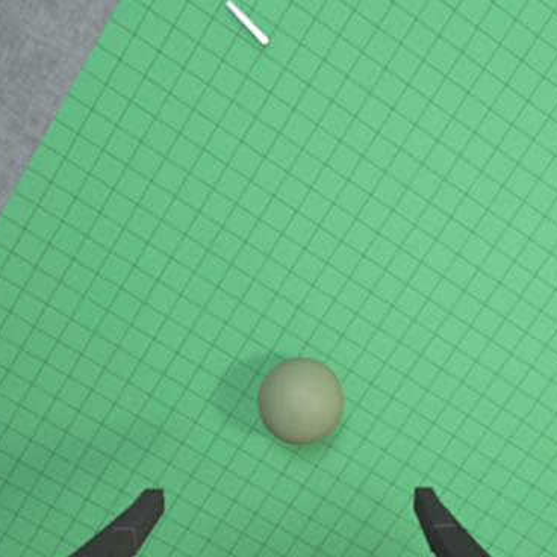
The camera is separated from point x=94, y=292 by 0.347 m.
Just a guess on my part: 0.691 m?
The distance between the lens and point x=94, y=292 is 0.347 m.
